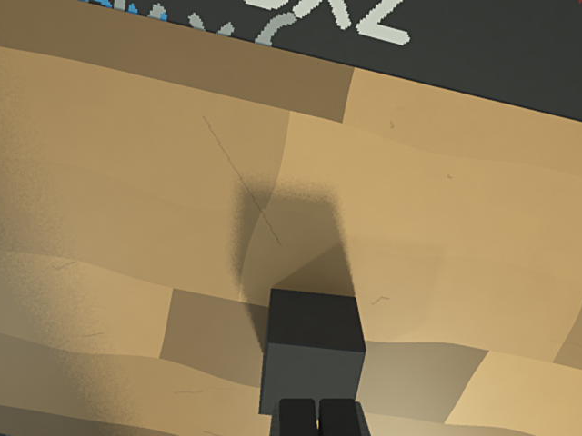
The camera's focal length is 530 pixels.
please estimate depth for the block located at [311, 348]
~0.199 meters
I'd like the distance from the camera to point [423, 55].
~0.192 meters
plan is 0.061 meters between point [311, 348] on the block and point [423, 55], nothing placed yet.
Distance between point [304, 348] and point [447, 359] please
~0.086 meters
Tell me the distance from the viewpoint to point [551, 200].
~0.214 meters
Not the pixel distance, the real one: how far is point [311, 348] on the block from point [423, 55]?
~0.115 meters
